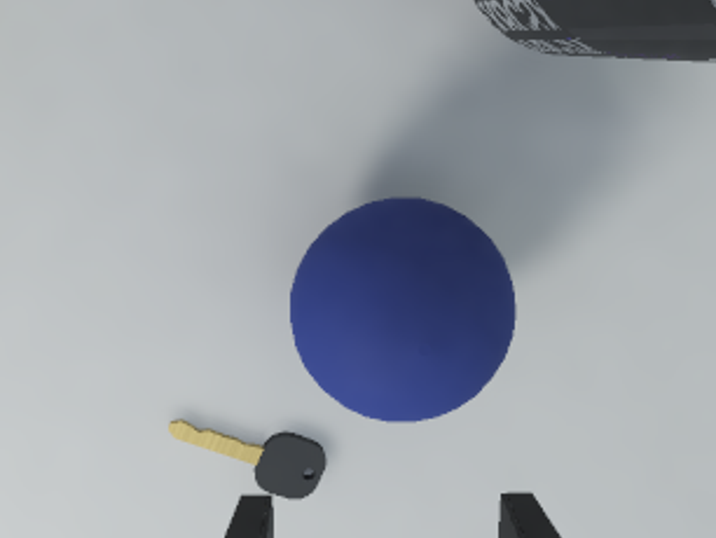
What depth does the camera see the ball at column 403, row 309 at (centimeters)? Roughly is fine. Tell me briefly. Roughly 19 centimetres from the viewpoint.
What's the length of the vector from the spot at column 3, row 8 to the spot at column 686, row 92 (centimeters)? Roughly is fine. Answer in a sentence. That's roughly 19 centimetres.
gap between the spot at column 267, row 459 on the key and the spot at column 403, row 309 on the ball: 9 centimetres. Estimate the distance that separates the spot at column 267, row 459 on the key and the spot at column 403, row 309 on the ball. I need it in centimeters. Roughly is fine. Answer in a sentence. It comes to 9 centimetres.
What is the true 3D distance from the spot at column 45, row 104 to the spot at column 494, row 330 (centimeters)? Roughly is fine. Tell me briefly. 13 centimetres
